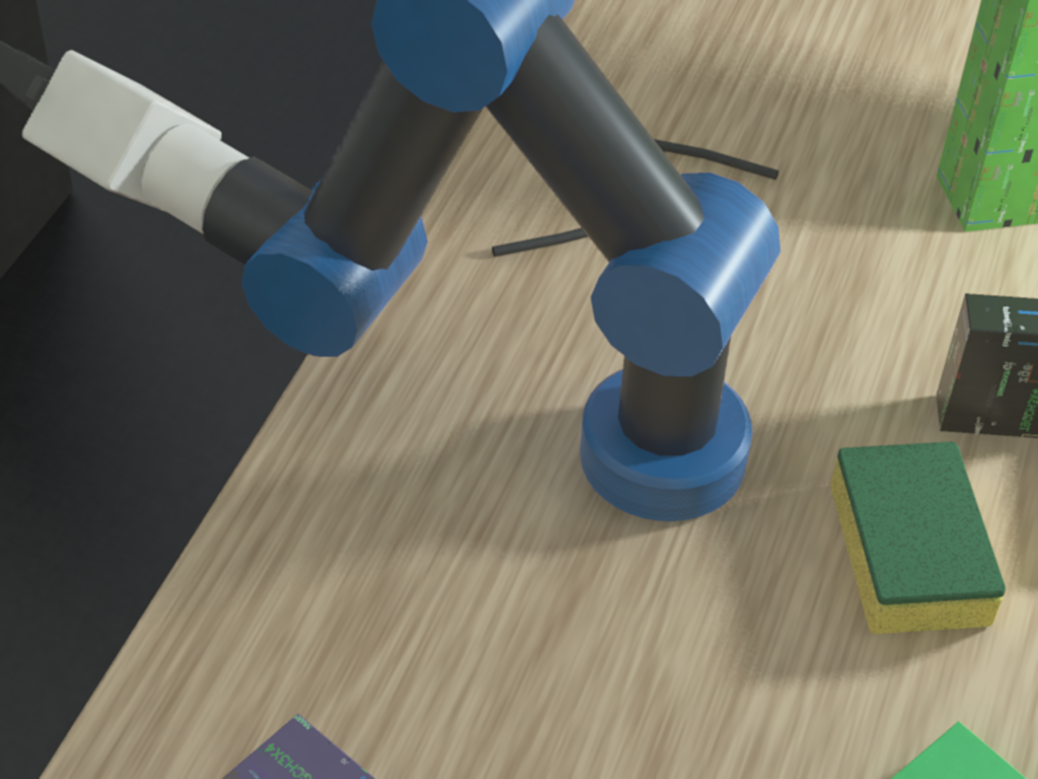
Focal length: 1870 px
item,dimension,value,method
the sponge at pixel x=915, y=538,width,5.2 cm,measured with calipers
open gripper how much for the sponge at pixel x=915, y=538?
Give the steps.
True size = 5.2 cm (from the question)
No estimate is needed, so the answer is 5.2 cm.
